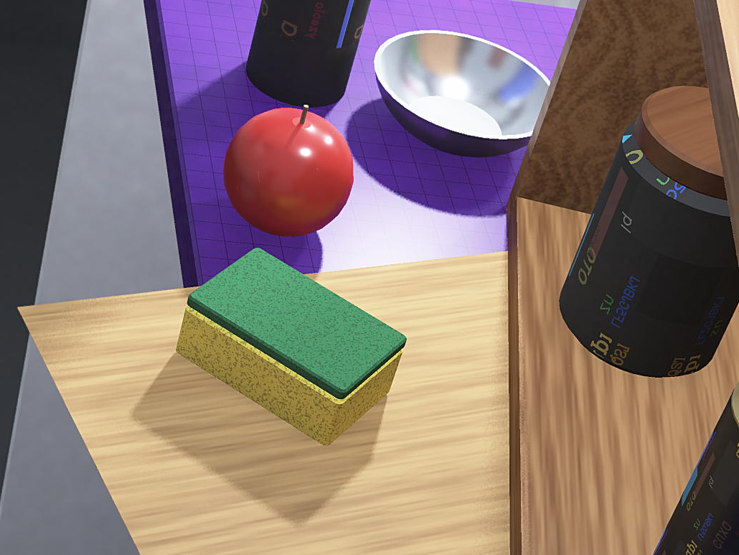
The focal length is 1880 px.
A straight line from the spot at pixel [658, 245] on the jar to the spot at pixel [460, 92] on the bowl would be 27.3 centimeters long.
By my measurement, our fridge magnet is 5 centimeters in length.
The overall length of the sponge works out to 9.9 centimeters.
